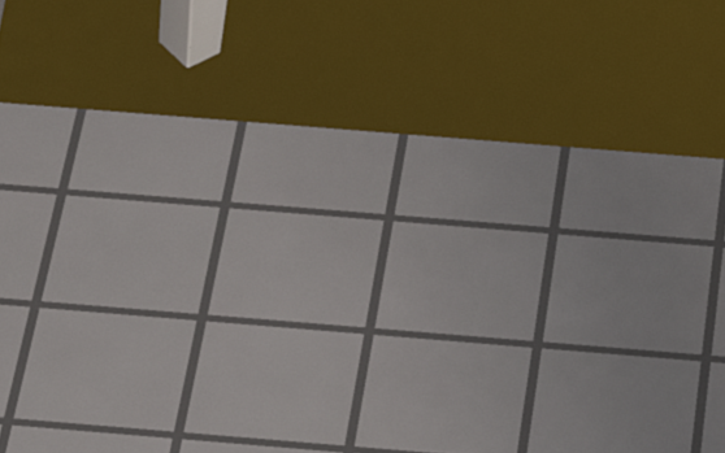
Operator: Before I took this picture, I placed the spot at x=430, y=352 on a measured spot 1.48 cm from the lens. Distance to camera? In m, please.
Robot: It looks closer to 1.48 m, so I'd double-check that 1.48 cm.
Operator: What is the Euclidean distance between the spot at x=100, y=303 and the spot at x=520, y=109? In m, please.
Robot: 1.04 m.
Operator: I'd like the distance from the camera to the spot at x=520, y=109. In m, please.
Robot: 2.52 m.
